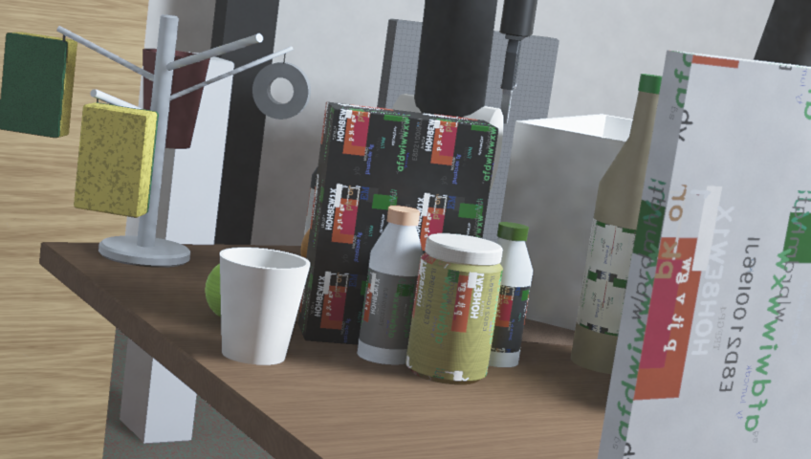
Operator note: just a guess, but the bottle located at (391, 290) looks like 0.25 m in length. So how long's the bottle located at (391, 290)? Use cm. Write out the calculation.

Distance ≈ 131.4 cm
Endpoints: (379, 363), (404, 207)
Size in the image = √((404 − 379)² + (363 − 207)²) = 158 px
Focal length ≈ 1380 px
Real size = distance × size in the image ÷ focal length = 131.4 × 158 ÷ 1380 = 15.0 cm
